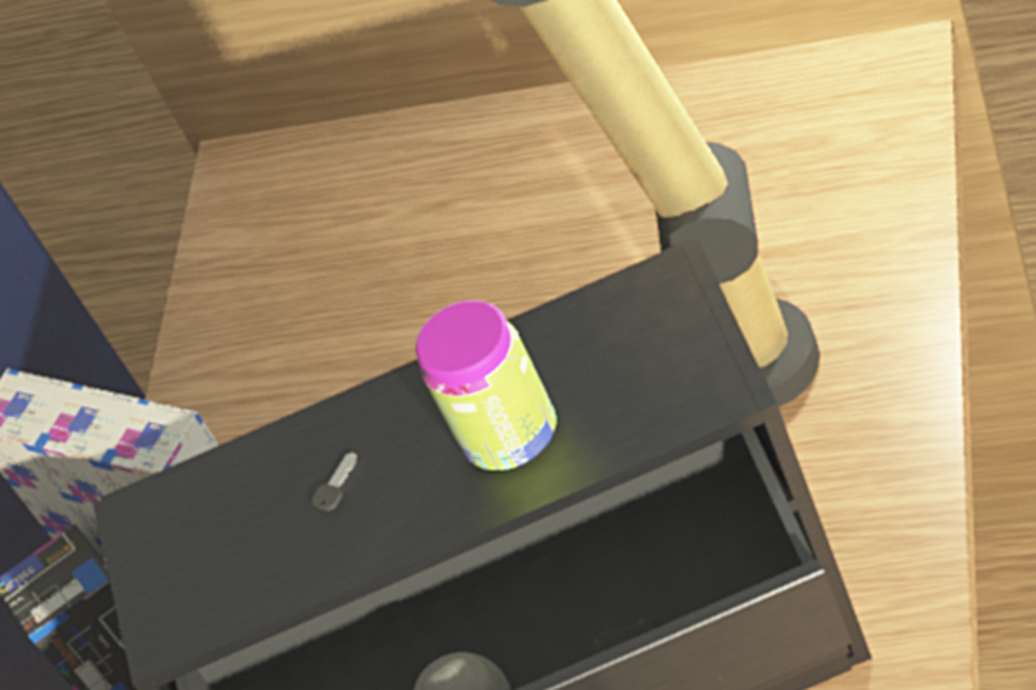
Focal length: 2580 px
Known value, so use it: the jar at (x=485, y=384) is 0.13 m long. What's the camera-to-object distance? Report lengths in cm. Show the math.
Physical span = 13.0 cm (given)
Edges: (445, 307), (522, 461)
Apparent span = sqrt((522 - 445)^2 + (461 - 307)^2) = 172 px
Depth = focal length * physical span / apparent span = 2580 * 13.0 / 172 = 195.0 cm
